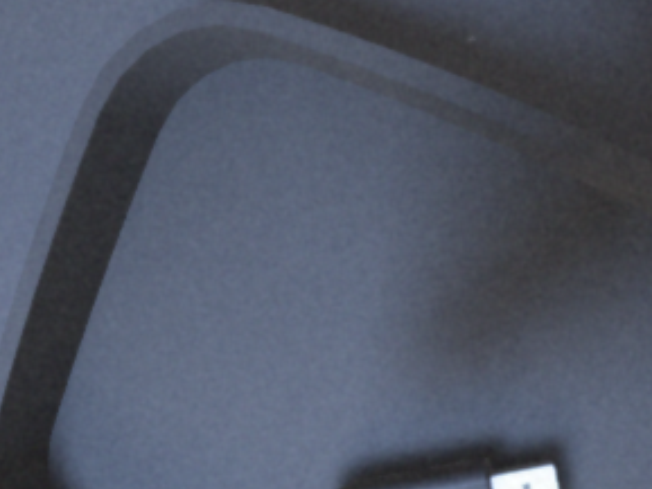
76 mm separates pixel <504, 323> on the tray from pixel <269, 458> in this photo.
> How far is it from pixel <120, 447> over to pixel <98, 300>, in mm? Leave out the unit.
46
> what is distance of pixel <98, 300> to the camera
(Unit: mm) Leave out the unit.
220
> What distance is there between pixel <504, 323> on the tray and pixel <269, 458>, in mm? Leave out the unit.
76
